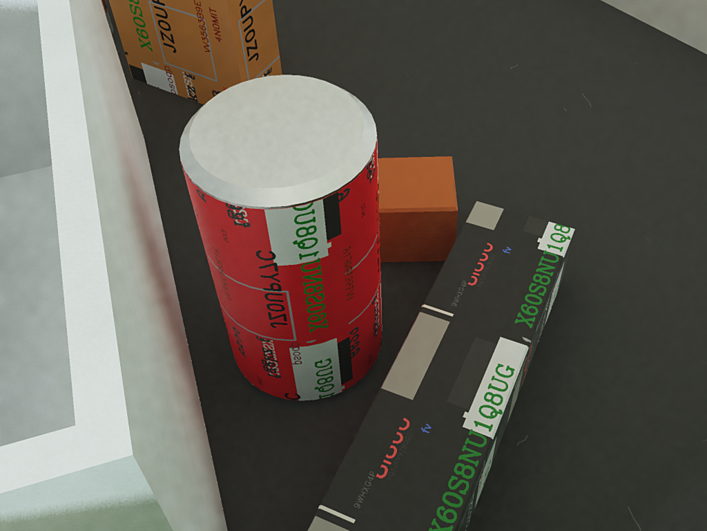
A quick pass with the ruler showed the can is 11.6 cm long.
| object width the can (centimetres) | 5.6 |
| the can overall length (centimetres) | 11.6 |
